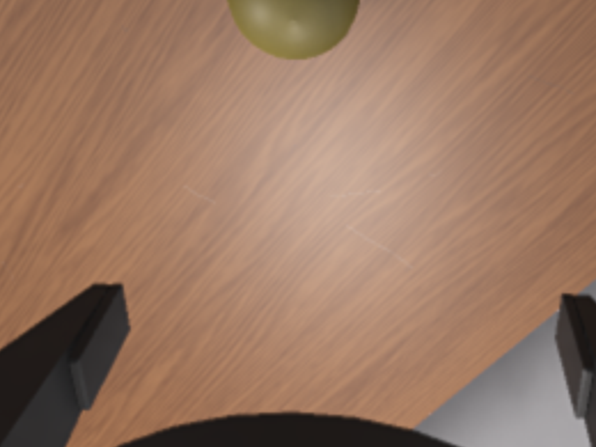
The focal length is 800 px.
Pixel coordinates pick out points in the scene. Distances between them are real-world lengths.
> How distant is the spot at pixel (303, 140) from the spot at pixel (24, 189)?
152 millimetres
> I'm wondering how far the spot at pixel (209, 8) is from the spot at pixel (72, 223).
157 millimetres
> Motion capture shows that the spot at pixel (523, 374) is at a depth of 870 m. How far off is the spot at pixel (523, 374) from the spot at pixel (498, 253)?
430 millimetres
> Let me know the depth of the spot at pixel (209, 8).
389 millimetres
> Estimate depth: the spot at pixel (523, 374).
It looks closer to 871 millimetres, so I'd double-check that 870 m.
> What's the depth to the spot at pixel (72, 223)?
476 millimetres
